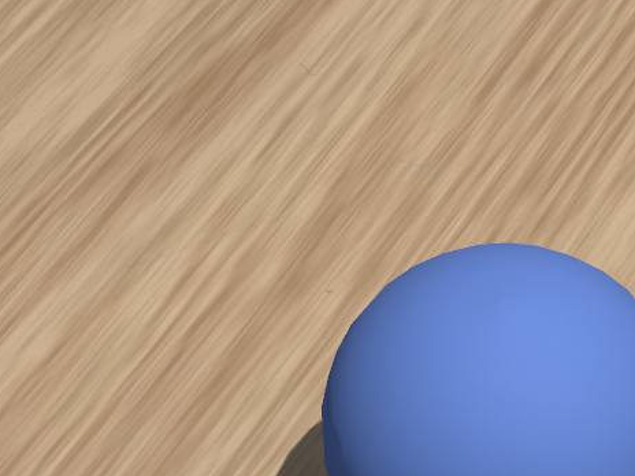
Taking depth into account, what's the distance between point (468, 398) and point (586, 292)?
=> That's roughly 0.9 inches.
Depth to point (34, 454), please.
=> Somewhere near 14.1 inches.
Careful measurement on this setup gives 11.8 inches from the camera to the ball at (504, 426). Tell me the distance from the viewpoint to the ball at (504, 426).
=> 11.8 inches.
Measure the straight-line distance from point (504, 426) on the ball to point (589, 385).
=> I get 0.5 inches.
